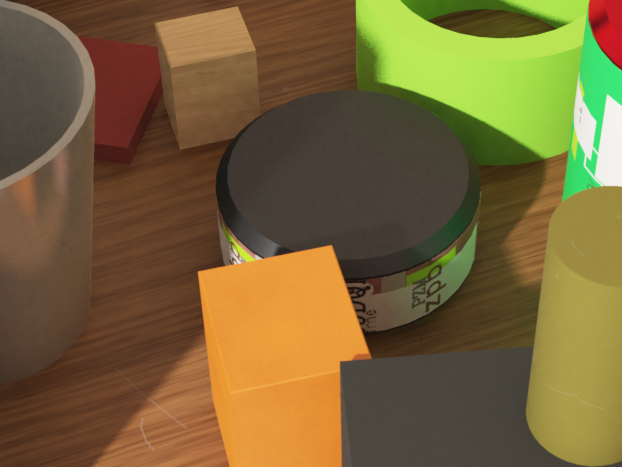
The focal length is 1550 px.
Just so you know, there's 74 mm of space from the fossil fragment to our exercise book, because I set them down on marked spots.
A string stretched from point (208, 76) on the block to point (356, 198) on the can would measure 81 mm.
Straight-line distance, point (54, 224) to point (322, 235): 84 mm.
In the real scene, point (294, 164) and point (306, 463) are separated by 107 mm, point to point.
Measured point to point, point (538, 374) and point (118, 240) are 198 mm apart.
